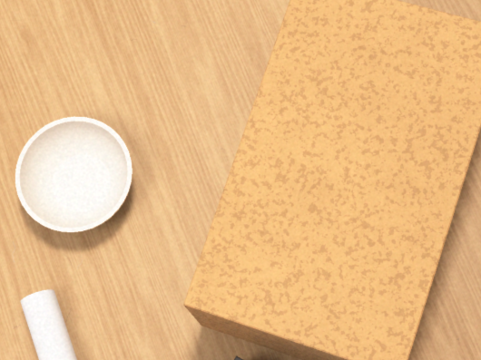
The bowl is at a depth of 34.2 inches.
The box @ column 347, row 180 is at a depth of 29.2 inches.
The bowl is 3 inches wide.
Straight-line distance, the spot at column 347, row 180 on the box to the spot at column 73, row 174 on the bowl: 8 inches.
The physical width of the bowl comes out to 3 inches.
